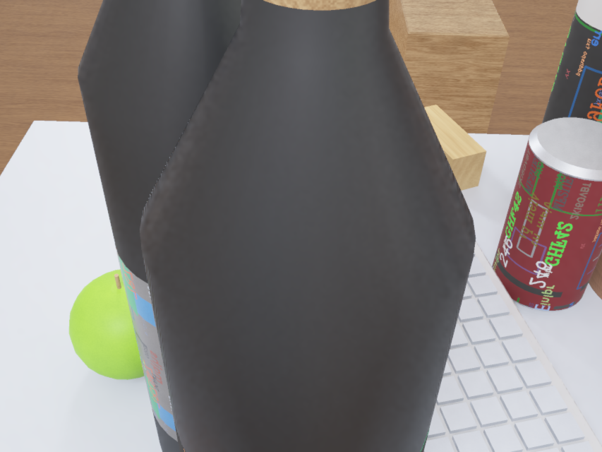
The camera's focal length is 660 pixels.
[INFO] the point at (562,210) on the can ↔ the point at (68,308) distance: 33.1 cm
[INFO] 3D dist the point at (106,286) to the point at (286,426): 25.1 cm
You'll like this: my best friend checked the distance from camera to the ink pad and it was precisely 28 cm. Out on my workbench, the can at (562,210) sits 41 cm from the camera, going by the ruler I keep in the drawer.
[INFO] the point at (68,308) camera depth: 46.7 cm
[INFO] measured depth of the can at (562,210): 41 cm
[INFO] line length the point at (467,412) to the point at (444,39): 155.9 cm
